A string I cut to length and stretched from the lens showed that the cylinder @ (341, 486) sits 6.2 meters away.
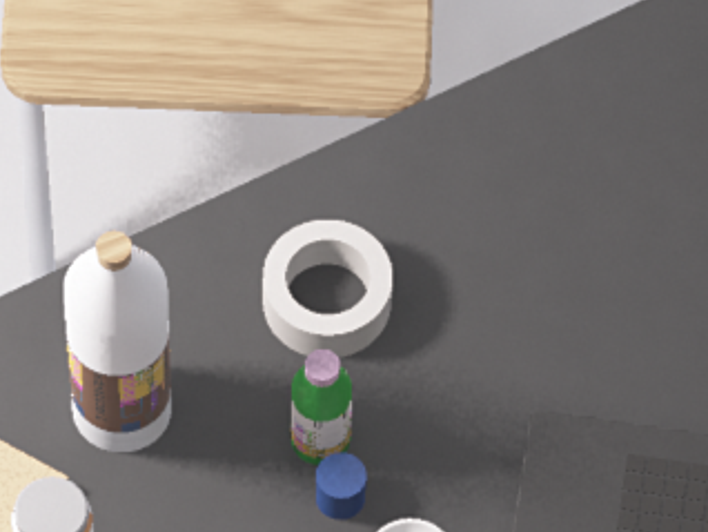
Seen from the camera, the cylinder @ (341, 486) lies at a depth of 6.2 meters.
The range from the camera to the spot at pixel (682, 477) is 6.26 meters.
